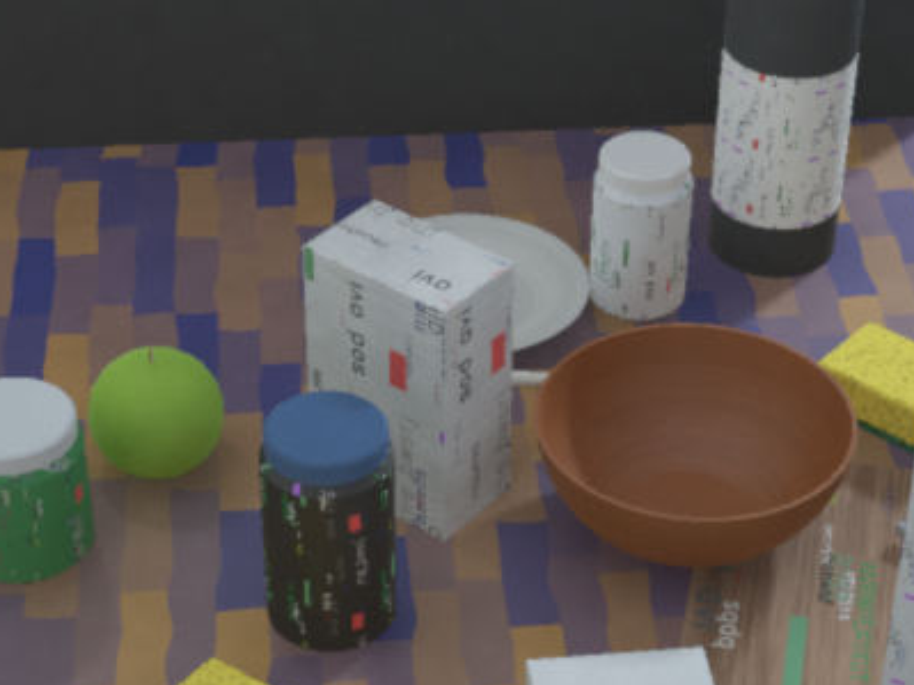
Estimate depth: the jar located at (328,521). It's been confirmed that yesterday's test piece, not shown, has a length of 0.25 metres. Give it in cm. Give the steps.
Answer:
Actual size ≈ 14.7 cm
Opposite edges: (327, 392), (327, 651)
Size in the image = 651 - 392 = 259 px
Focal length ≈ 2480 px
Depth = focal length · actual size / size in the image = 2480 · 14.7 / 259 = 140.8 cm
